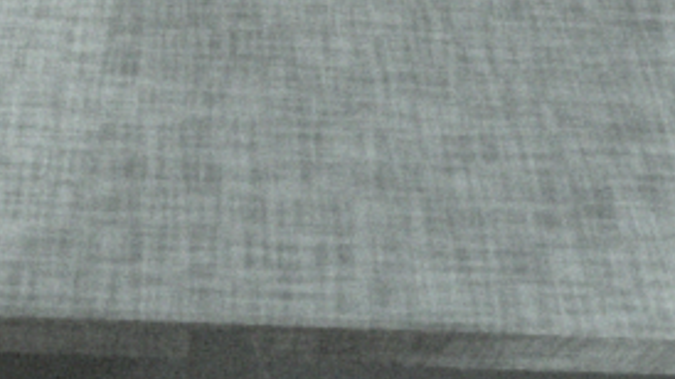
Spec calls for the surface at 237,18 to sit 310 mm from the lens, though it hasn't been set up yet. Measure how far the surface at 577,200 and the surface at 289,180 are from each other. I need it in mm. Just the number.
92

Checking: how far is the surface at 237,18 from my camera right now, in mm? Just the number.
349

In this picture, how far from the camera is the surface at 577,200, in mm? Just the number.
330

